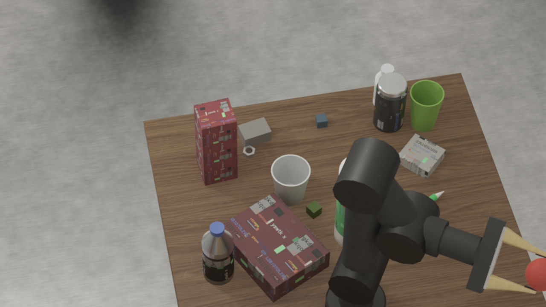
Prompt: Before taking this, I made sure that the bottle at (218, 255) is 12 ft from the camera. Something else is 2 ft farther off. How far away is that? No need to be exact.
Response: 14 ft.

